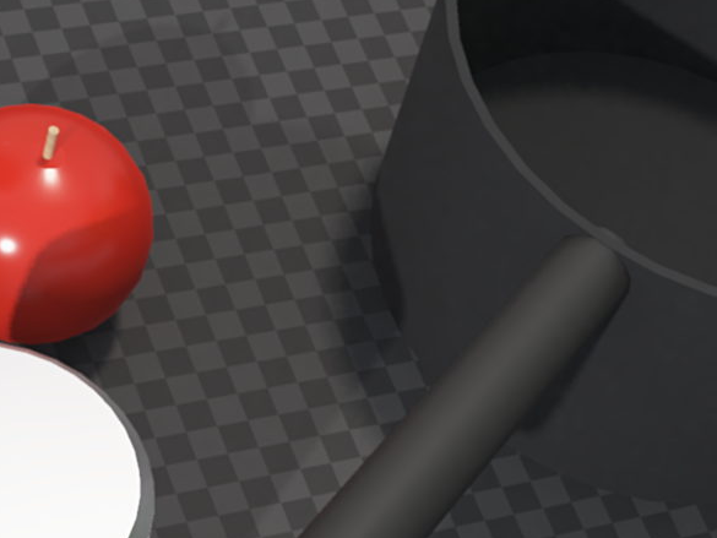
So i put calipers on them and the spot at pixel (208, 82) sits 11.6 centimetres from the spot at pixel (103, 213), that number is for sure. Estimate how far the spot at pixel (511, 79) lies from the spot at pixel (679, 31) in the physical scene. It comes to 5.5 centimetres.
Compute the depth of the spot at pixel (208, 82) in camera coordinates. It's 80.5 centimetres away.
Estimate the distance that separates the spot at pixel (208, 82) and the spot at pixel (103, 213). I get 11.6 centimetres.
